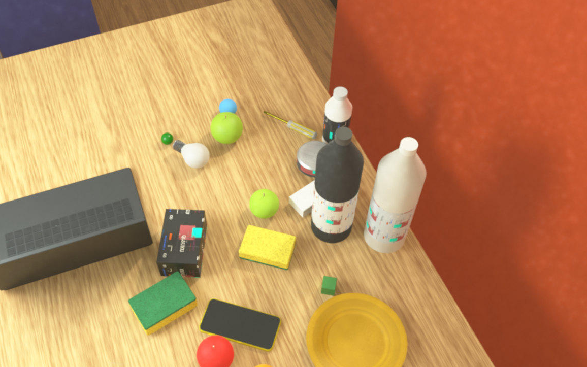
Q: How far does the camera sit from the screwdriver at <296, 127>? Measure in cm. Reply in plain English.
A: The camera sees the screwdriver at <296, 127> at a depth of 150.8cm.
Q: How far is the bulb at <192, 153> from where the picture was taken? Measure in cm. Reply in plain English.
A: The z-distance from the camera to the bulb at <192, 153> is 141.2cm.
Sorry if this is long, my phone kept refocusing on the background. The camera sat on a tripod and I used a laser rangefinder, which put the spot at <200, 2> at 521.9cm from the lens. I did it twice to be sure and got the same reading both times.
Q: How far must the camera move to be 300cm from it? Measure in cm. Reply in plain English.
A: That would be 221.9cm.
